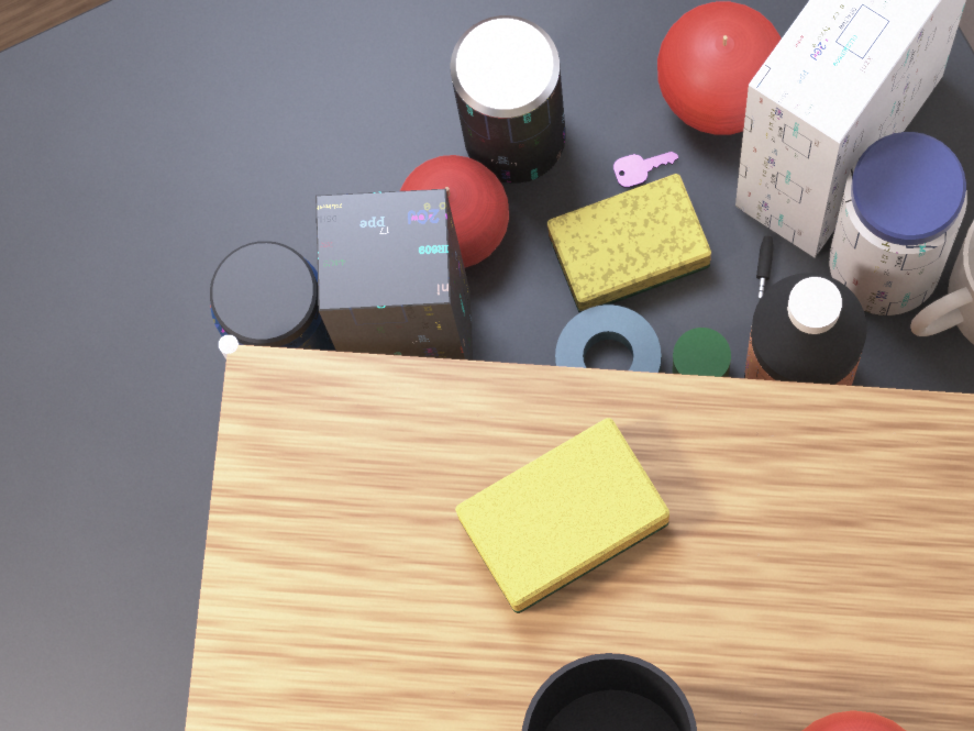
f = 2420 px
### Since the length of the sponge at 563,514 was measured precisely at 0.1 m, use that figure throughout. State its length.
The span of the sponge at 563,514 along its longest direction is 0.1 m.

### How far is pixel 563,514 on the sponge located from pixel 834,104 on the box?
The straight-line distance between pixel 563,514 on the sponge and pixel 834,104 on the box is 0.28 m.

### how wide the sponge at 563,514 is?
Width-wise, the sponge at 563,514 comes in at 0.07 m.

